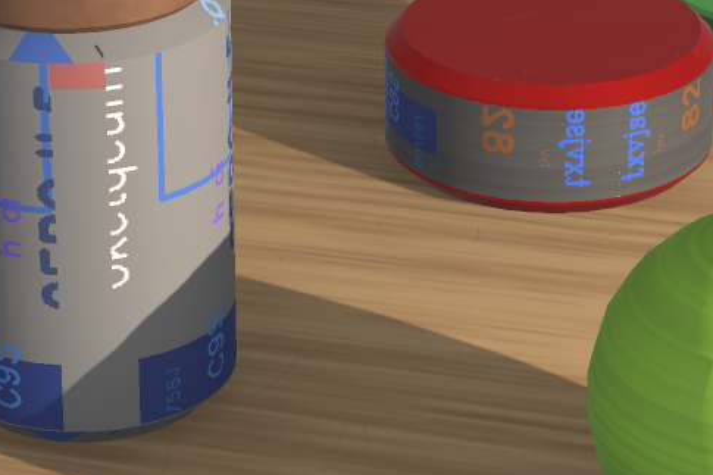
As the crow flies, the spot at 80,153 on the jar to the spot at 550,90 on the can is 167 mm.
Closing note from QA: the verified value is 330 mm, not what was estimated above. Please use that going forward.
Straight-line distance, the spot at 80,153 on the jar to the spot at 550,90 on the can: 330 mm.
